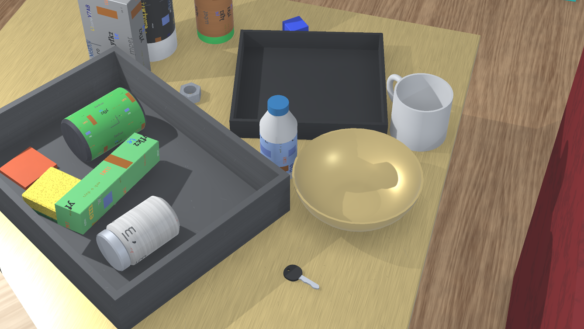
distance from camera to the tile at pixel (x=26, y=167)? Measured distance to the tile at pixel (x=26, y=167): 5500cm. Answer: Roughly 132.6cm. The 5500cm figure must have the wrong number or unit.
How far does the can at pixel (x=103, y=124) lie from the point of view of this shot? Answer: 131cm
